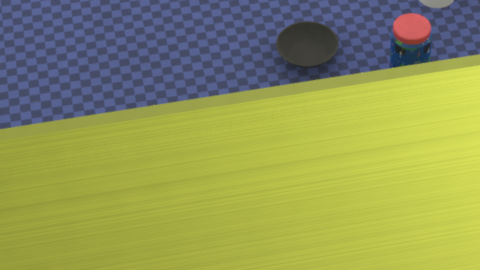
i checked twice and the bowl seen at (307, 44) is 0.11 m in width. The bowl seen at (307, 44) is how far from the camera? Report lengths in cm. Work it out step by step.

Physical size = 11.0 cm (given)
Endpoints: (276, 44), (338, 44)
Size in pixels = 338 - 276 = 62 px
Focal length ≈ 1440 px
Distance from the camera = focal length * physical size / size in pixels = 1440 * 11.0 / 62 = 255.5 cm
